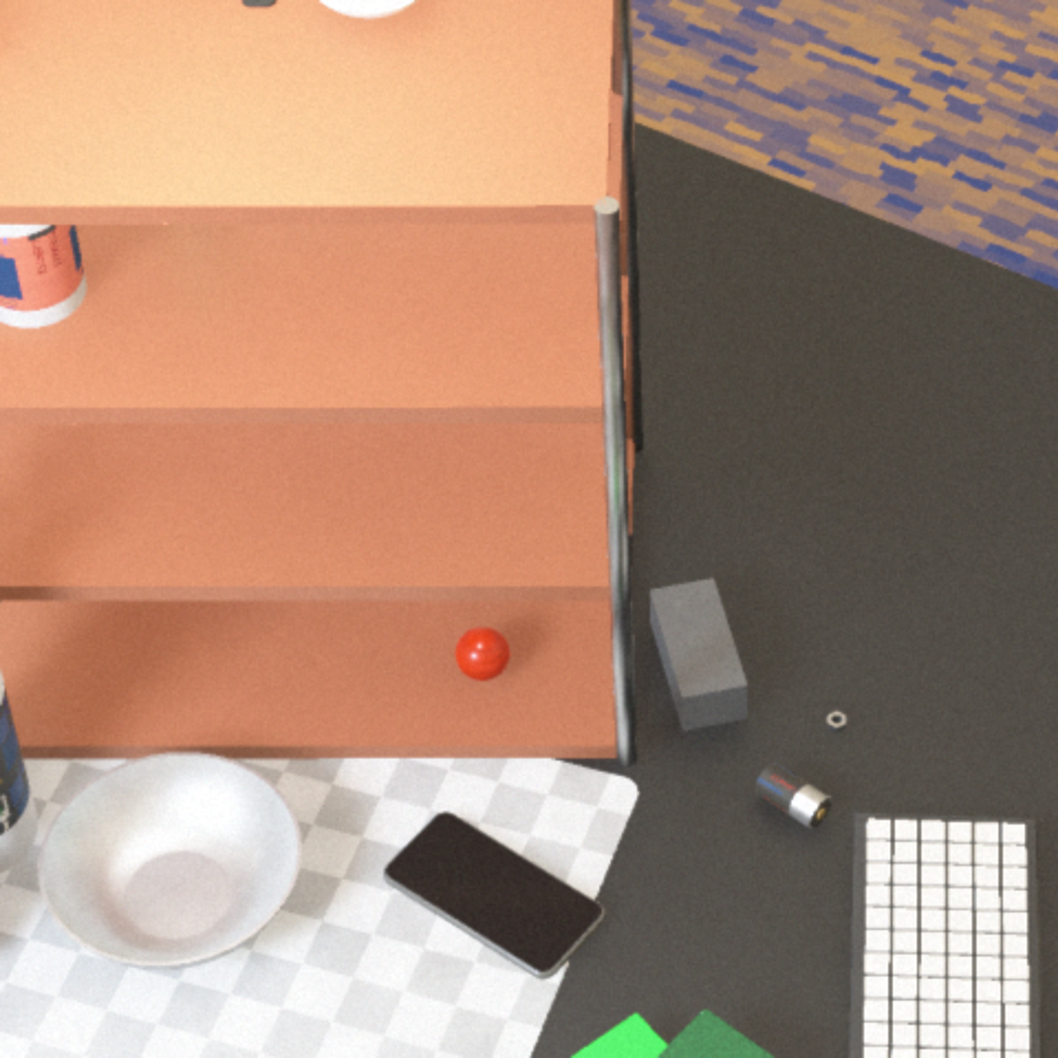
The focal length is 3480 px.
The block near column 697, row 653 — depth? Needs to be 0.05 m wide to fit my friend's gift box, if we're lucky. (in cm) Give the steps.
True size ~ 5.2 cm
Edge pixels: (665, 664), (732, 643)
Apparent size = sqrt((732 - 665)**2 + (664 - 643)**2) = 70 px
Distance from the camera = focal length * true size / apparent size = 3480 * 5.2 / 70 = 258.5 cm
